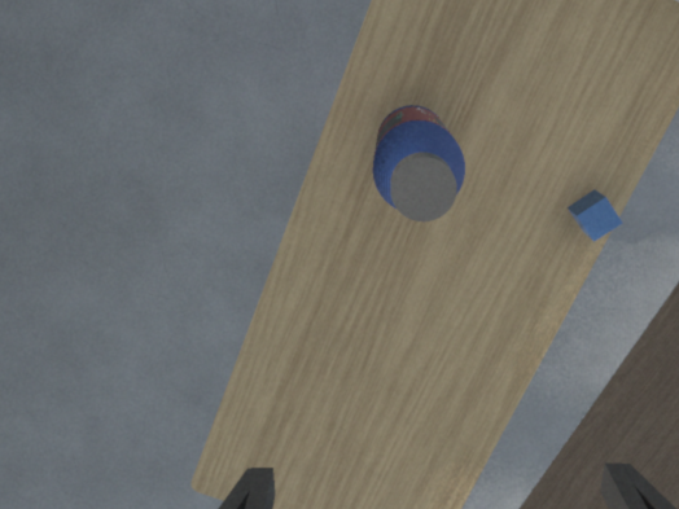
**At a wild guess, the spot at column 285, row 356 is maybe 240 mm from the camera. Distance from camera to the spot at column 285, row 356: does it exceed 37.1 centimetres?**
Yes

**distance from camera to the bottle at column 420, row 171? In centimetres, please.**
25.8 centimetres

